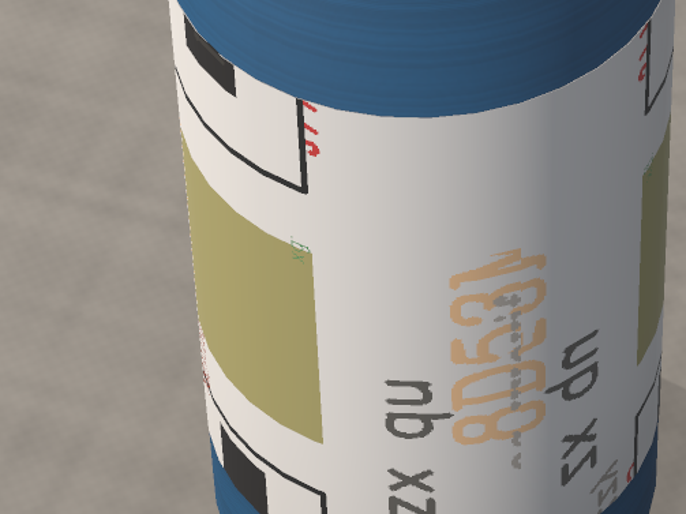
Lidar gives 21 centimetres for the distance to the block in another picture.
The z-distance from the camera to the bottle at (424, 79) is 42.1 centimetres.
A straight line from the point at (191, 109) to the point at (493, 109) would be 4.2 centimetres long.
